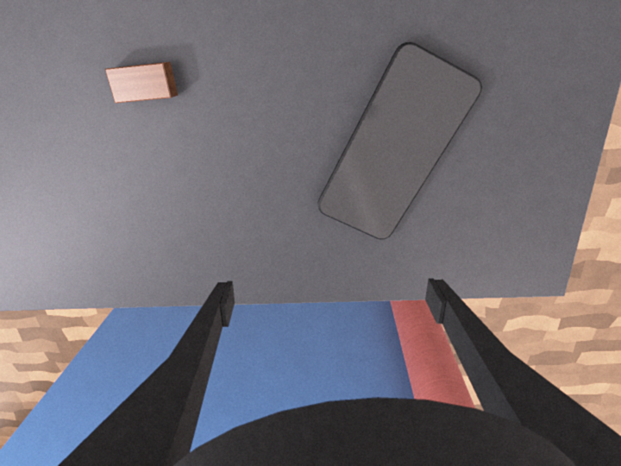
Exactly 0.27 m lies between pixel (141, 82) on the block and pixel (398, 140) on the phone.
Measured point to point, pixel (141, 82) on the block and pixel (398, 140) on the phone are 0.27 m apart.
